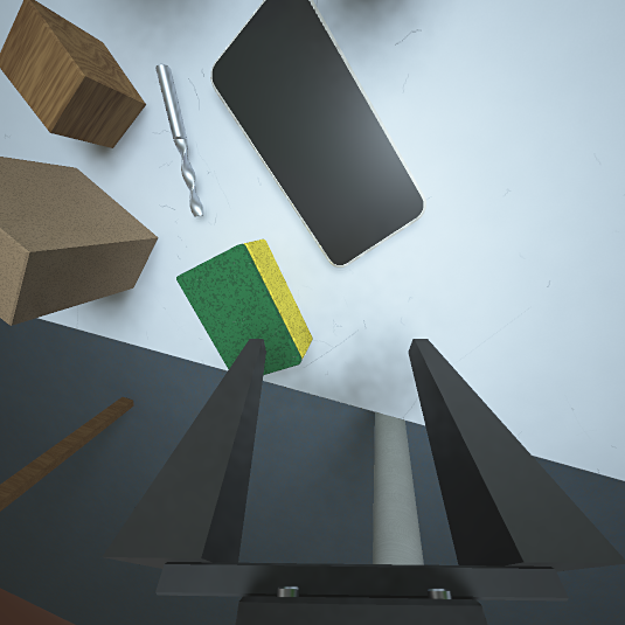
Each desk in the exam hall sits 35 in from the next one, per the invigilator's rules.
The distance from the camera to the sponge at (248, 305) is 7 in.
